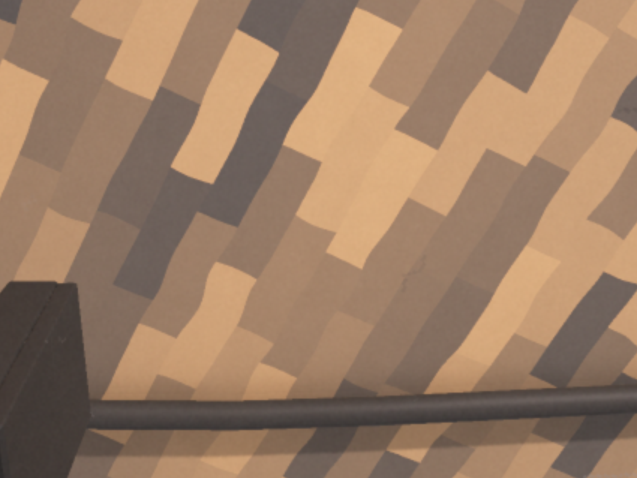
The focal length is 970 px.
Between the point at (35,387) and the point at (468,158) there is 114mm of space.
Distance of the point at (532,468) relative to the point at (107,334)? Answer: ~112mm.
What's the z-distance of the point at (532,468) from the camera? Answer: ~249mm.
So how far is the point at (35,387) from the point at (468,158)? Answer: 114mm.
